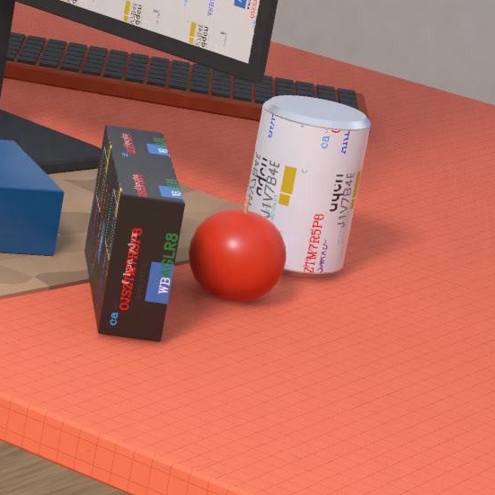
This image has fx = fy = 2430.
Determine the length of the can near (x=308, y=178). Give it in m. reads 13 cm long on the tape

0.13 m

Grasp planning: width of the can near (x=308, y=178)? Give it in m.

0.08 m

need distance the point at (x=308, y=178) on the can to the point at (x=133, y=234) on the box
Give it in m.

0.23 m

